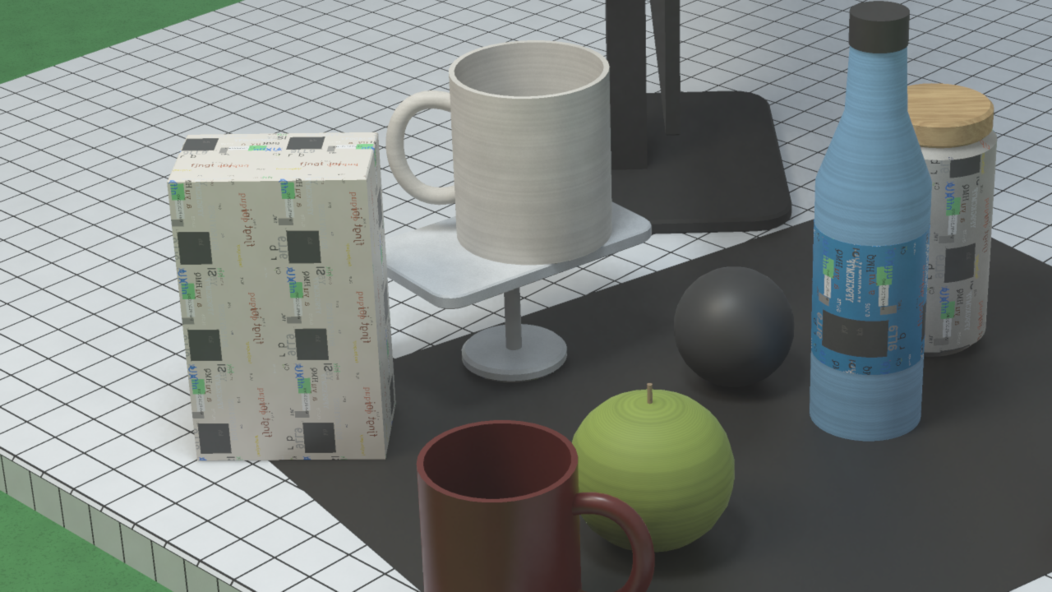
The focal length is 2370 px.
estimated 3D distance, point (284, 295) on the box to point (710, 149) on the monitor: 0.46 m
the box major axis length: 0.17 m
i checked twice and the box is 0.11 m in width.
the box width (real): 0.11 m
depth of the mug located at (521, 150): 1.27 m
